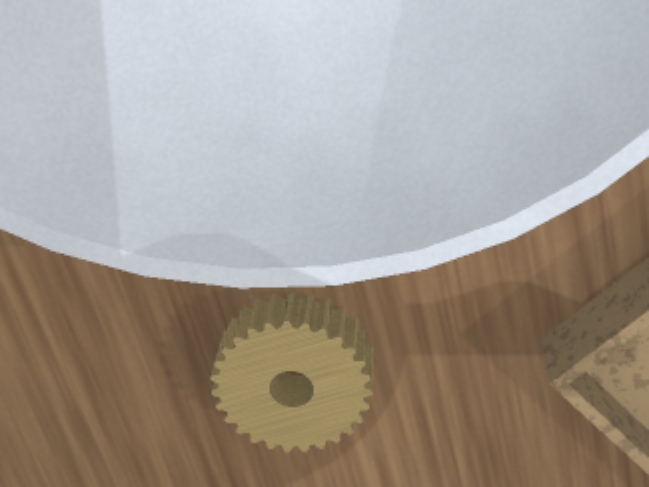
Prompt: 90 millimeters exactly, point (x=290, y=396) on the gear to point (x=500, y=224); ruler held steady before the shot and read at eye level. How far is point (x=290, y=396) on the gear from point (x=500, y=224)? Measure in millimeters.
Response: 90 millimeters.

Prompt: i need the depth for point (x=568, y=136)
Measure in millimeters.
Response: 180 millimeters.

